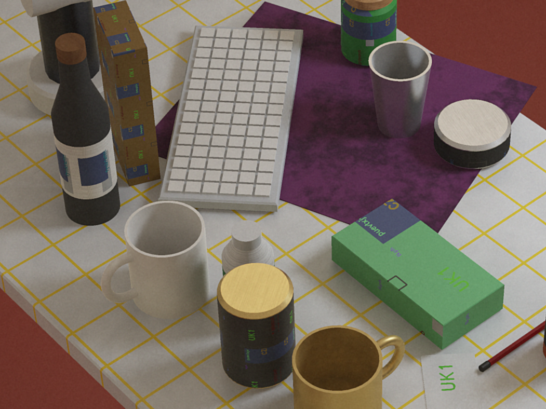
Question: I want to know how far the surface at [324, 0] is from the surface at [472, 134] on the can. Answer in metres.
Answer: Estimated: 0.33 m.

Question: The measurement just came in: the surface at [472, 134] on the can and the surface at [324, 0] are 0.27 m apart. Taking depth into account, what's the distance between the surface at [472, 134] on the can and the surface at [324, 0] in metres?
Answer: It's 0.27 m.

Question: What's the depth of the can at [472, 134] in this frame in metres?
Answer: That's 1.68 m.

